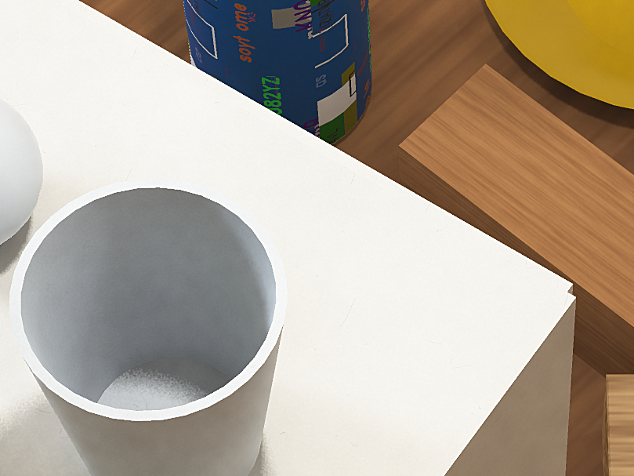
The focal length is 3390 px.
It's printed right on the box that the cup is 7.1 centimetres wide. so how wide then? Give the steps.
True size ≈ 7.1 cm (given)
No estimate is needed, so the answer is 7.1 cm.
